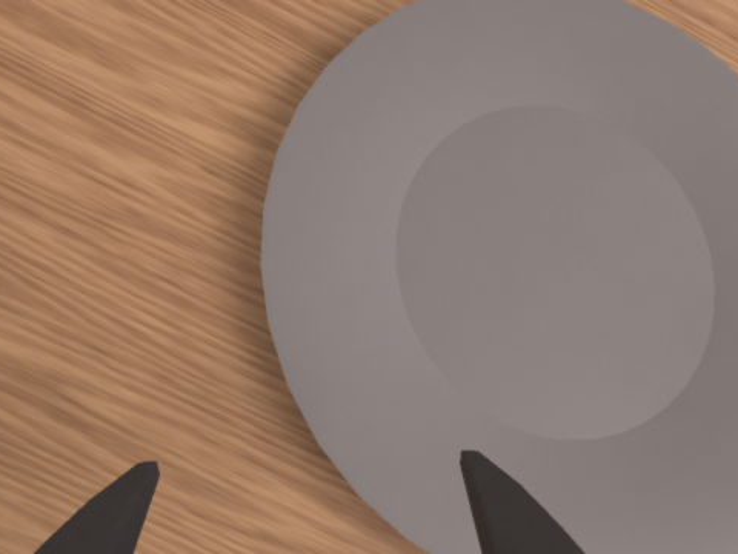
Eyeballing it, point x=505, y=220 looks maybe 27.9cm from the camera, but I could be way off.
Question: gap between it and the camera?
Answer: around 22.8cm

